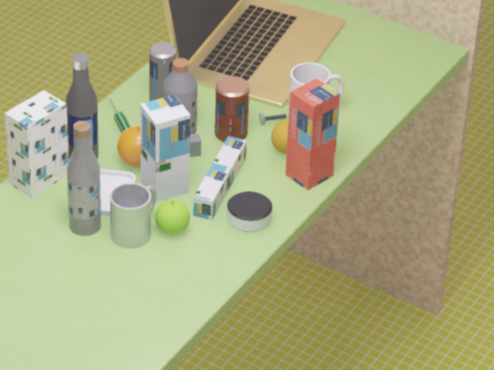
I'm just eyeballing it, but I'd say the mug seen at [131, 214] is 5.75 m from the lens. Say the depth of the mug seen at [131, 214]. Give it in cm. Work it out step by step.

Real size ≈ 11.9 cm
Endpoints: (133, 183), (133, 248)
Size in pixels = 248 - 183 = 65 px
Focal length ≈ 1730 px
Depth = focal length * real size / size in pixels = 1730 * 11.9 / 65 = 316.7 cm
